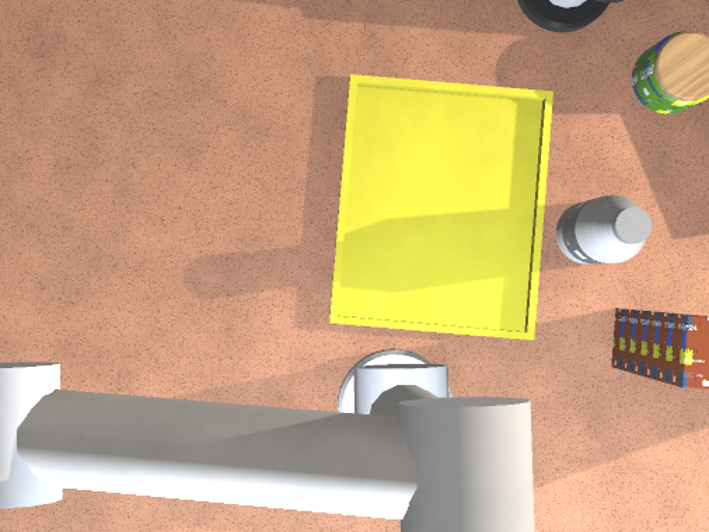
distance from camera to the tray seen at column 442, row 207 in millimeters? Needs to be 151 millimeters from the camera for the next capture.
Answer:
1614
